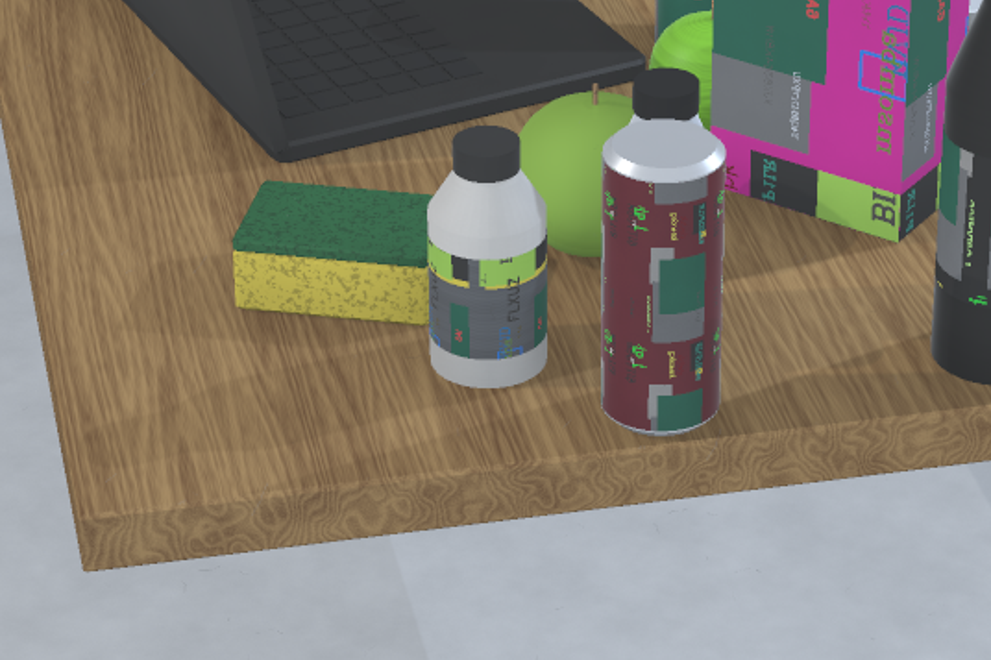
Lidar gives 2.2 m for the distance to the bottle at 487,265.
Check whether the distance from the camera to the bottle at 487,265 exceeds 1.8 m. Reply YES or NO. YES.
